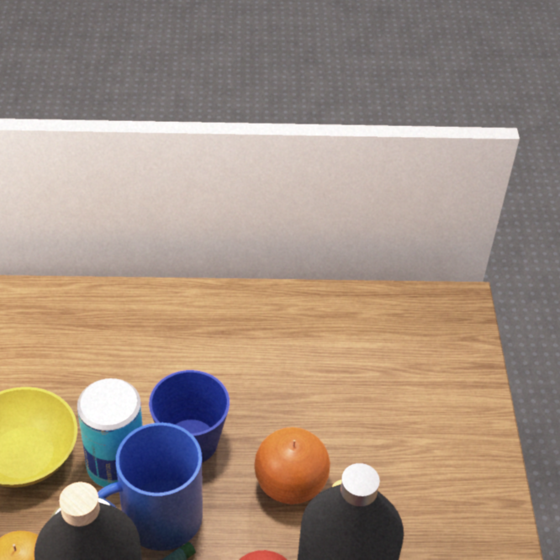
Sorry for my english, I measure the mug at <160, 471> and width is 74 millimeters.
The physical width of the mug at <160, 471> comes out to 74 millimeters.
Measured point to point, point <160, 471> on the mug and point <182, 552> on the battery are 75 millimeters apart.
